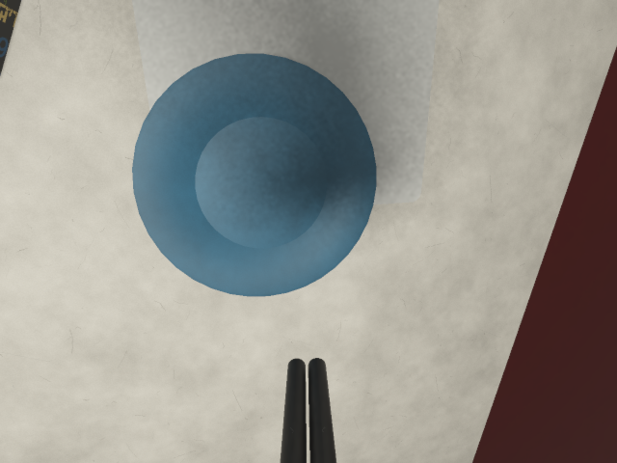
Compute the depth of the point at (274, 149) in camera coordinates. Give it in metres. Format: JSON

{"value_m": 0.26}

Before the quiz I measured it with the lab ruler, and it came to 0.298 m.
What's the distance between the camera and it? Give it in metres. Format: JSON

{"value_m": 0.298}

